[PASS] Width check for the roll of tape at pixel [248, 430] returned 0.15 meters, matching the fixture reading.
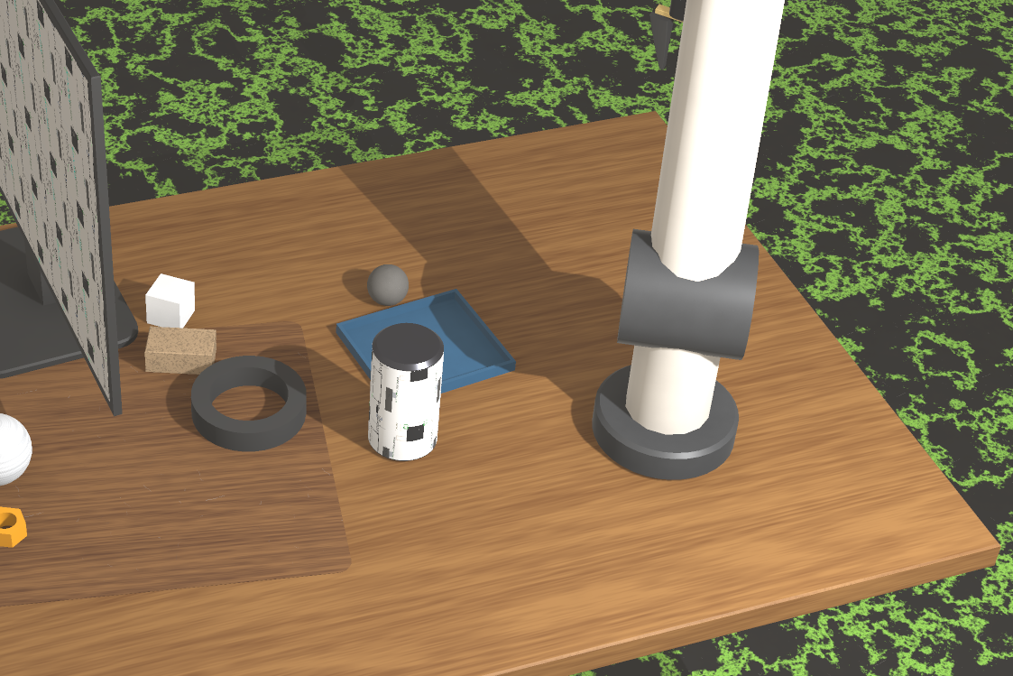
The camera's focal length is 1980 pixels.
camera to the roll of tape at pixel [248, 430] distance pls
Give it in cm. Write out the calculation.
Actual size = 15.0 cm (your figure)
Edges: (191, 403), (306, 403)
Size in the image = 306 - 191 = 115 px
Depth = focal length * actual size / size in the image = 1980 * 15.0 / 115 = 258.3 cm
